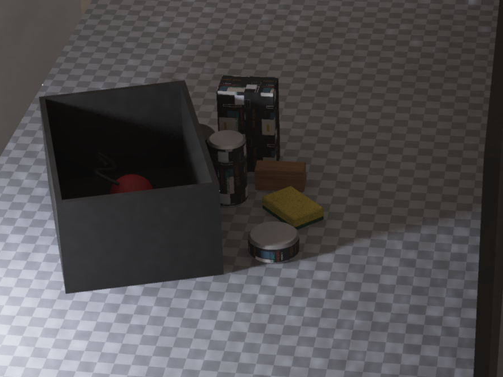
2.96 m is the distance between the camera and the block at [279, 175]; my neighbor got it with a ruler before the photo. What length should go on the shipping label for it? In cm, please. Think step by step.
Depth = 296.0 cm (given)
Opposite edges: (255, 175), (305, 176)
Size in the image = √((305 - 255)² + (176 - 175)²) = 50 px
Focal length ≈ 1690 px
Real size = depth · size in the image / focal length = 296.0 · 50 / 1690 = 8.8 cm
